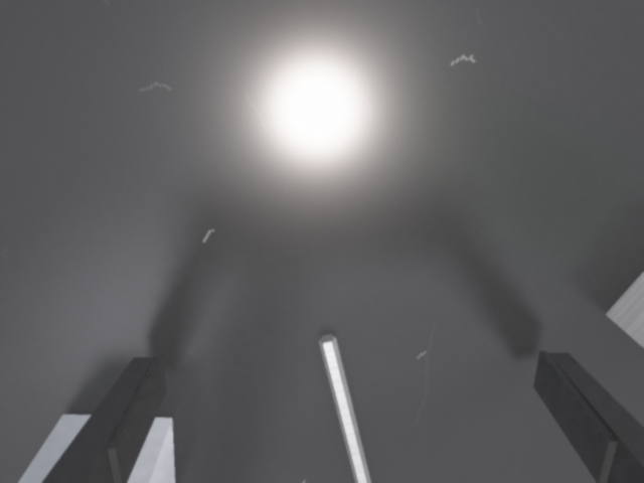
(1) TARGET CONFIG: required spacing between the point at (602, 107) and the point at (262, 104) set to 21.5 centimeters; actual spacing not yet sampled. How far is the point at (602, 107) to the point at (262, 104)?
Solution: Approximately 8.2 centimeters.
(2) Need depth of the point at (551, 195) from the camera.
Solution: 12.7 centimeters.
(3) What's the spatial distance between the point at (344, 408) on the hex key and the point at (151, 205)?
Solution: approx 7.8 centimeters
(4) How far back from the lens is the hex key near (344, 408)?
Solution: That's 14.4 centimeters.
